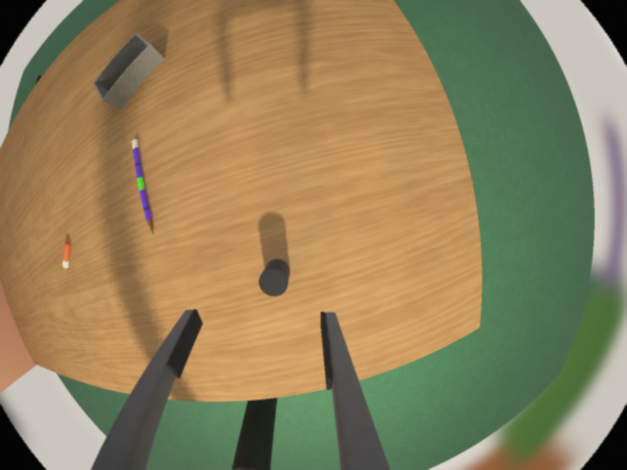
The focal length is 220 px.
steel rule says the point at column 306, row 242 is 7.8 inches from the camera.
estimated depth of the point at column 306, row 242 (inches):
7.8
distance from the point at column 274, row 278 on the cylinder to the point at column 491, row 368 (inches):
87.8
